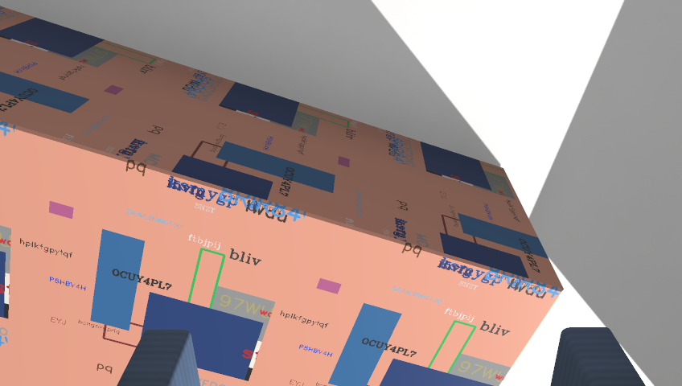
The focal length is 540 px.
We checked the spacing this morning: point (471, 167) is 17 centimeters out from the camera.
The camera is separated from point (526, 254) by 13 centimeters.
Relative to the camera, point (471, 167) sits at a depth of 17 centimeters.
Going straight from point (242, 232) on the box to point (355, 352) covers 4 centimeters.
